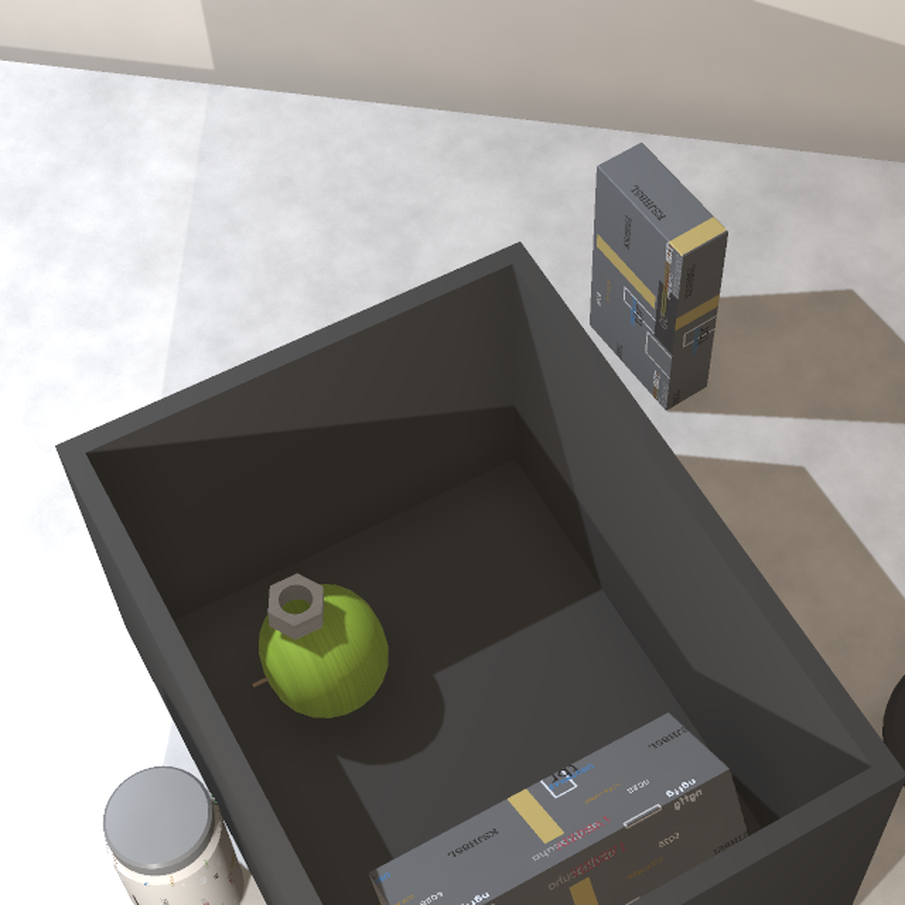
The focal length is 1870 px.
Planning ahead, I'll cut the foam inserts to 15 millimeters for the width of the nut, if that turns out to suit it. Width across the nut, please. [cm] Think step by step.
Distance from the camera: about 112.8 cm
Opposite edges: (269, 606), (323, 606)
Span in the image = 323 - 269 = 54 px
True span = distance from the camera * span in the image / focal length = 112.8 * 54 / 1870 = 3.3 cm
